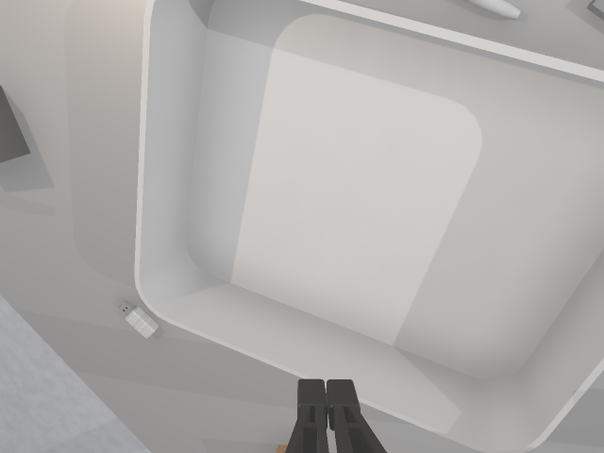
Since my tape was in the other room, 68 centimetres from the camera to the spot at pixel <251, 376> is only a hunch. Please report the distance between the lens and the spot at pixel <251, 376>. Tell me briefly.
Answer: Around 41.3 centimetres.
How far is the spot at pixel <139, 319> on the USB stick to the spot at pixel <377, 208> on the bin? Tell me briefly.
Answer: Approximately 26 centimetres.
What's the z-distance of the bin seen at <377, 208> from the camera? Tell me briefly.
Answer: The bin seen at <377, 208> sits about 29.8 centimetres away.
